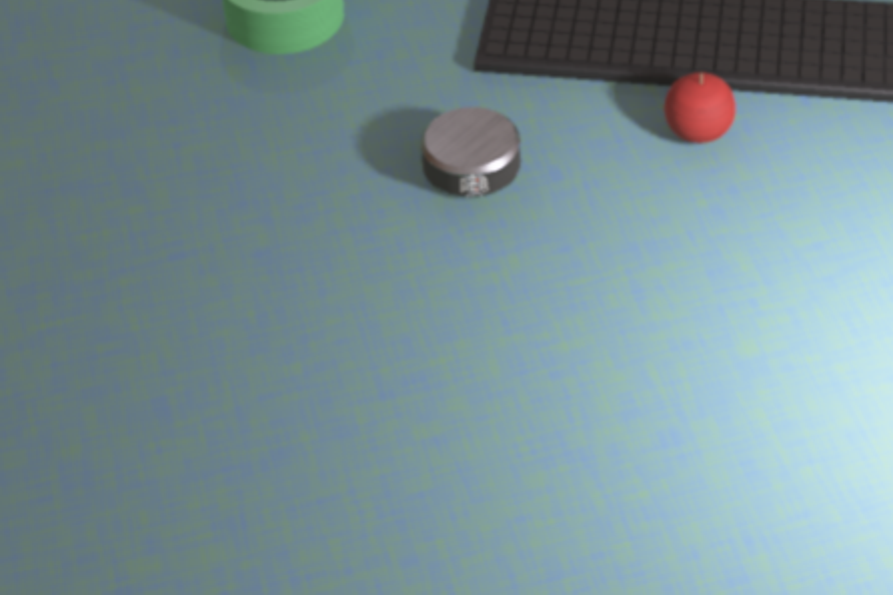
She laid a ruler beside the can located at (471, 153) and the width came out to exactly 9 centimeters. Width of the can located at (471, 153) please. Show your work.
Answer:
Physical span ≈ 9.0 cm (from the question)
So the width is 9.0 cm.
